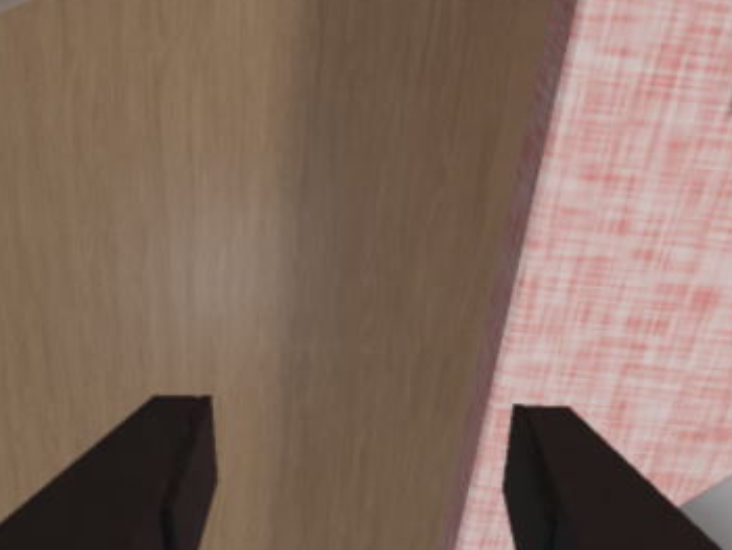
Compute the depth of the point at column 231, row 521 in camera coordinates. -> ~1378 millimeters.
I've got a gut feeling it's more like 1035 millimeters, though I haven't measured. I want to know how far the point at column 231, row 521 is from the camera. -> ~1378 millimeters.
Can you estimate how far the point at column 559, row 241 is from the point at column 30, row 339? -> ~1129 millimeters.
